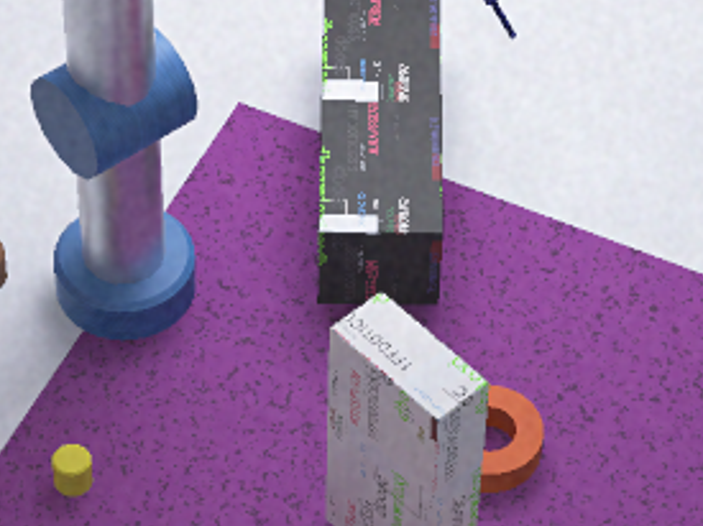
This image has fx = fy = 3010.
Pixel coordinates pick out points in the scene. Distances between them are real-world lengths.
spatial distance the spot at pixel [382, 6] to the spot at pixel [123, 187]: 0.25 meters
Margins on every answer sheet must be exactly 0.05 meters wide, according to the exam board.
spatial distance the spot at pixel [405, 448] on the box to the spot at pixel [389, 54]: 0.35 meters
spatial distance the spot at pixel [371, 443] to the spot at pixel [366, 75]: 0.31 meters
